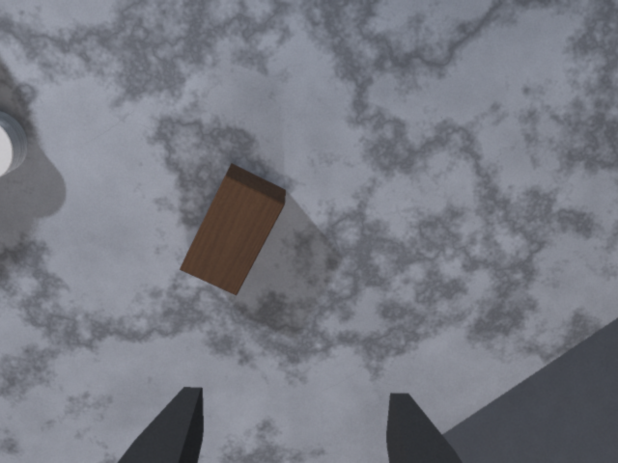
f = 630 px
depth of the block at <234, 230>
About 353 mm

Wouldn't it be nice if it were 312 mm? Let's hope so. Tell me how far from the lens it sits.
About 353 mm

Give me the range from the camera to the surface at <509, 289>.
About 404 mm

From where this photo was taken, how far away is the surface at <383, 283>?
About 401 mm

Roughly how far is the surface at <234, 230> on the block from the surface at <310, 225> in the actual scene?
About 55 mm

